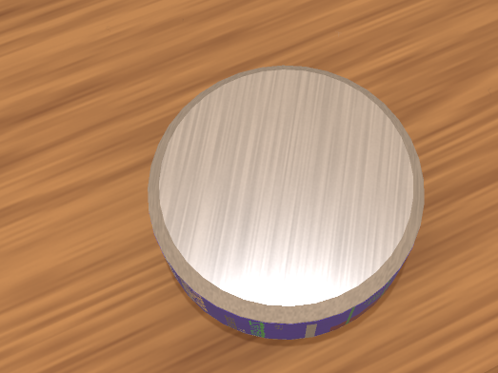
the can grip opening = 8 cm
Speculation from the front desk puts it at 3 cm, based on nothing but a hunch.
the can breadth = 8 cm
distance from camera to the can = 21 cm
